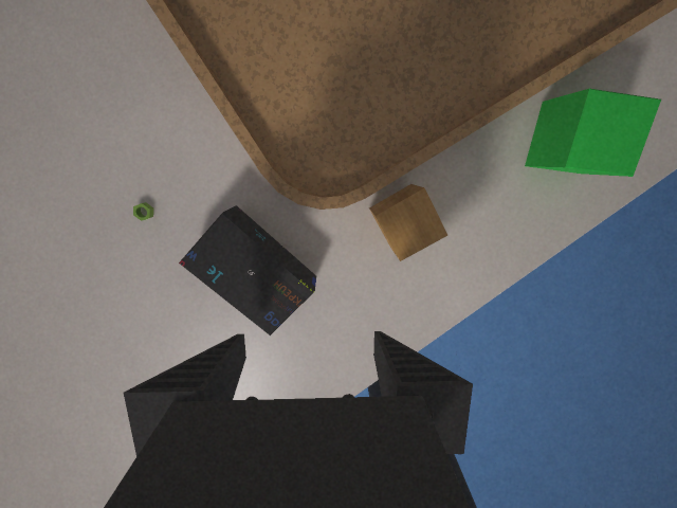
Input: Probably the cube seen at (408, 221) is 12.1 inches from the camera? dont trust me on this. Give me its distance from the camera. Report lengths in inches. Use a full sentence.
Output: The distance between the lens and the cube seen at (408, 221) is 7 inches.
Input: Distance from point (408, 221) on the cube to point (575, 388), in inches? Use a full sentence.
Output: Taking depth into account, point (408, 221) on the cube and point (575, 388) are 49.6 inches apart.
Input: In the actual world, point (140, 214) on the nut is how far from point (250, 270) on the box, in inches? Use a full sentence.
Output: A straight line from point (140, 214) on the nut to point (250, 270) on the box would be 3.2 inches long.
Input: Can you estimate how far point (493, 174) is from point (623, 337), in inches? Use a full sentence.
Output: A straight line from point (623, 337) to point (493, 174) would be 47 inches long.
